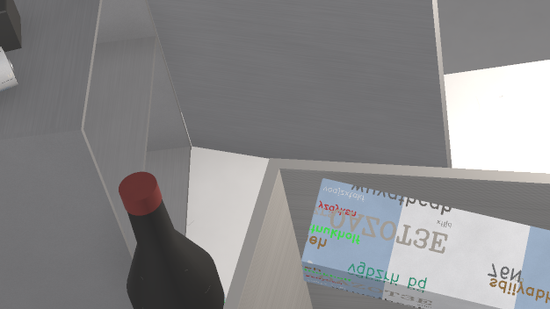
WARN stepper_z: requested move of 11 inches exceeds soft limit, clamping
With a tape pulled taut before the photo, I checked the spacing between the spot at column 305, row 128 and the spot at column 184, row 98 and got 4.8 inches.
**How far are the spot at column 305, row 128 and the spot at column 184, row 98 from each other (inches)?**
4.8 inches

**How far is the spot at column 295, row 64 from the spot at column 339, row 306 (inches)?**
roughly 8.6 inches

